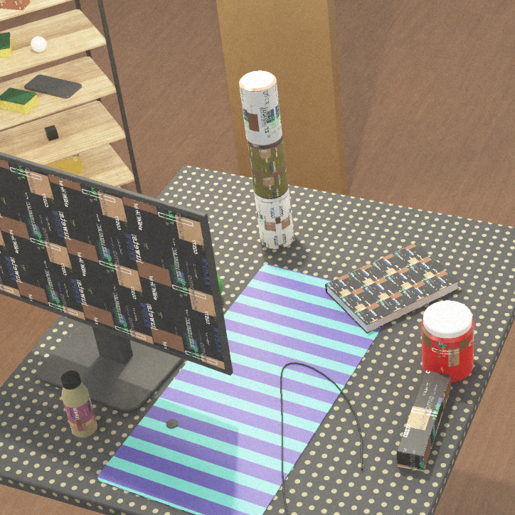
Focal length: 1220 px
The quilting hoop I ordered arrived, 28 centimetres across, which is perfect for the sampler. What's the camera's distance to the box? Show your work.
True span ≈ 4.8 cm
Edge pixels: (410, 416), (438, 425)
Span in the image = sqrt((438 - 410)^2 + (425 - 416)^2) = 29 px
Depth = focal length * true span / span in the image = 1220 * 4.8 / 29 = 201.9 cm
